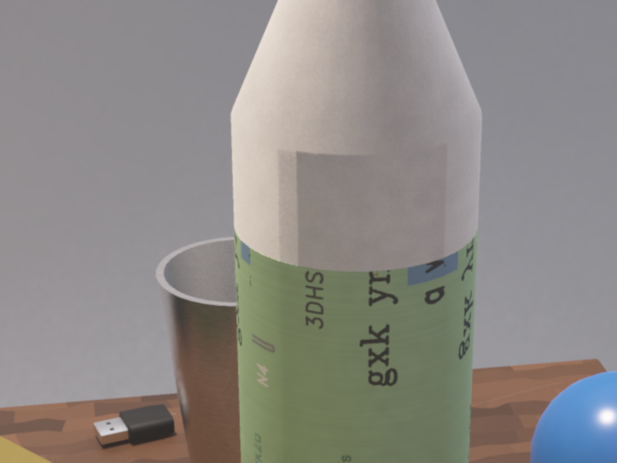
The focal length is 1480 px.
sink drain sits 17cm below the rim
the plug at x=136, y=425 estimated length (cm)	3
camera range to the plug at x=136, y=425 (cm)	63
